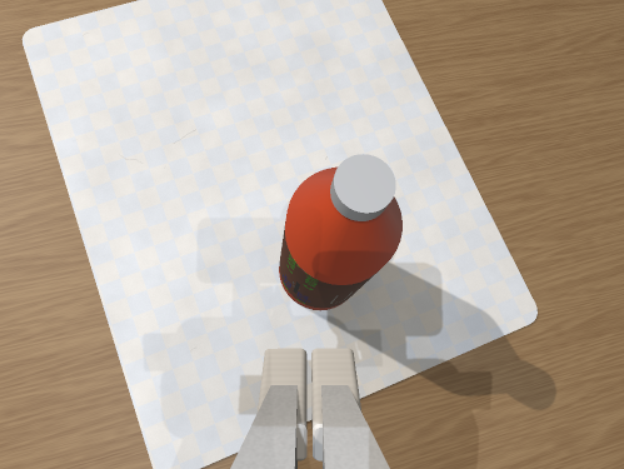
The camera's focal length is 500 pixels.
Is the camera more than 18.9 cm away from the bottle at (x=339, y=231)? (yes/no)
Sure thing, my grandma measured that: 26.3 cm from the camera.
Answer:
Yes.
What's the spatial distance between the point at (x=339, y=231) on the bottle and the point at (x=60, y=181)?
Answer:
28.9 cm.
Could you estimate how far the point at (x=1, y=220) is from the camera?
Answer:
41.8 cm.
